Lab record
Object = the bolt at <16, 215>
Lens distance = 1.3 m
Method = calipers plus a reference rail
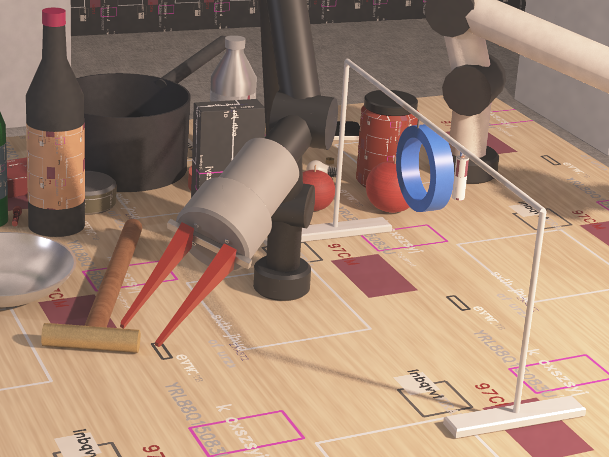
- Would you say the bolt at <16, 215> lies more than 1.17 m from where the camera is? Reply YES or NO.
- YES
